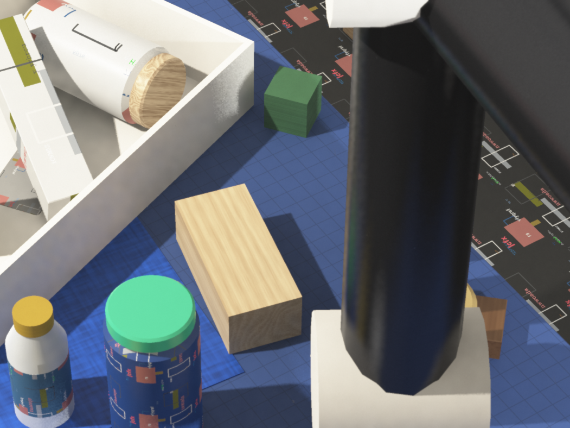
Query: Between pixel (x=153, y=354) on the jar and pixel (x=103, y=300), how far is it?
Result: Straight line: 0.2 m.
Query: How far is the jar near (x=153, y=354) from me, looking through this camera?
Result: It's roughly 1.3 m from the lens.
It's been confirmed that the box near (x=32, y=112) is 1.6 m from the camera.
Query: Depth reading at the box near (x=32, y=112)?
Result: It's 1.6 m away.
